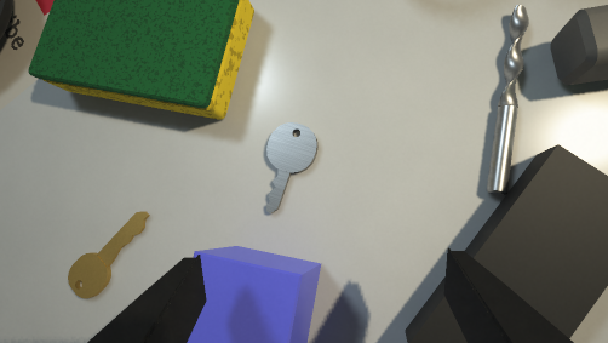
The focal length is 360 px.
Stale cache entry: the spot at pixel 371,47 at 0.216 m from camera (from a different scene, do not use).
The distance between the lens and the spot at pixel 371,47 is 0.172 m.
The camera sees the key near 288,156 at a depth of 0.169 m.
